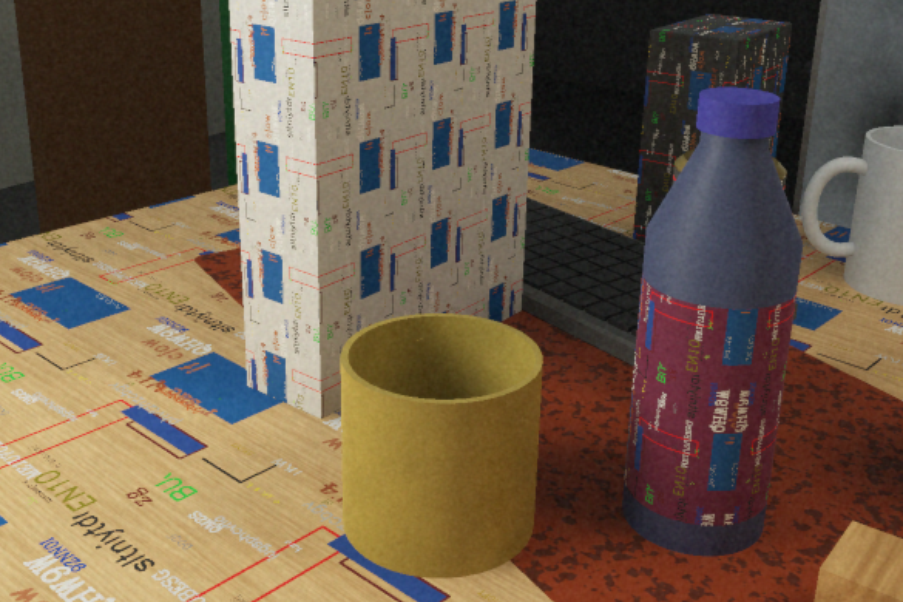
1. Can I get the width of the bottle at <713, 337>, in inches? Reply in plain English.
Somewhere near 2.3 inches.
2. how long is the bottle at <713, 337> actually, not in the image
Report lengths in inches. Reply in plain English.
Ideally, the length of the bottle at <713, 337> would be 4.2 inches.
Roughly 7.5 inches.
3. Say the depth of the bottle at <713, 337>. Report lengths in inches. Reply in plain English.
Maybe 16.5 inches.
